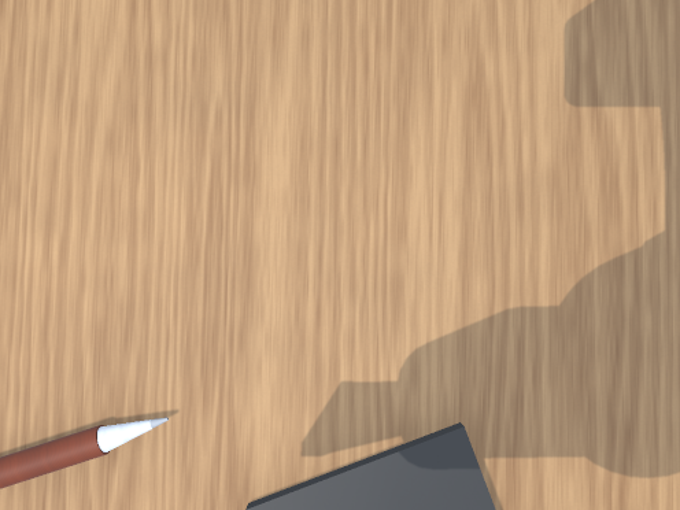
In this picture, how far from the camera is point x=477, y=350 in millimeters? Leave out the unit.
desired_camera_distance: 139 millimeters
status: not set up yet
181

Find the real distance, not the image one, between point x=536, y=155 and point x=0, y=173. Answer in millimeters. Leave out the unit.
179

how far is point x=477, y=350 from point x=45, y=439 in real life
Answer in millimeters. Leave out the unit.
144

